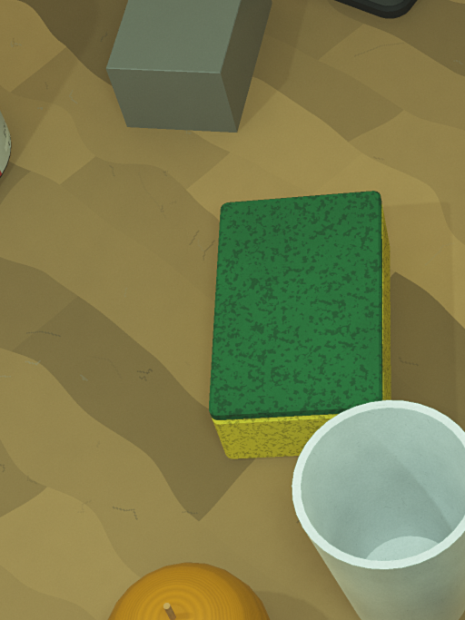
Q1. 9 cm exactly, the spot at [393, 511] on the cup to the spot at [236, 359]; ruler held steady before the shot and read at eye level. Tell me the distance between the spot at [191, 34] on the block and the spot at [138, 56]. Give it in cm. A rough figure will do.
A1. 3

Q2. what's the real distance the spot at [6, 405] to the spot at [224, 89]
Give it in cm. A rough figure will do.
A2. 18

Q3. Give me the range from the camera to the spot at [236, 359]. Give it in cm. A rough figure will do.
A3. 69

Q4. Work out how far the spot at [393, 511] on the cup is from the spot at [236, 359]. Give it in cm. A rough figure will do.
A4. 9

